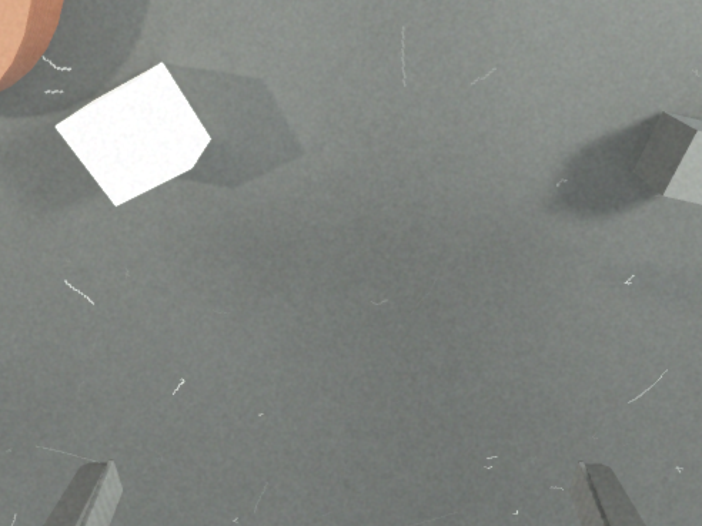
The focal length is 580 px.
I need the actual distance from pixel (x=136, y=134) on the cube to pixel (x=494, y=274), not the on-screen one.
About 6 in.
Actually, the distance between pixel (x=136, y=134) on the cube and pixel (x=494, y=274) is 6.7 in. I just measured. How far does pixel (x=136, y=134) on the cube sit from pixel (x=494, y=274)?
That's given as 6.7 in.
